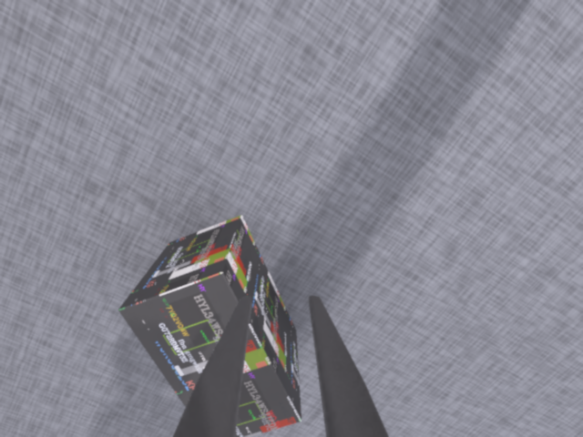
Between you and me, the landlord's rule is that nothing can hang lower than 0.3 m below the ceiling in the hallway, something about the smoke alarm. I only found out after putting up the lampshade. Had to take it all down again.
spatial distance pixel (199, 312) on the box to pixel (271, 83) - 0.16 m
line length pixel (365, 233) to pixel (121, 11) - 0.24 m
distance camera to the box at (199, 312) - 0.19 m
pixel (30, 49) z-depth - 0.23 m
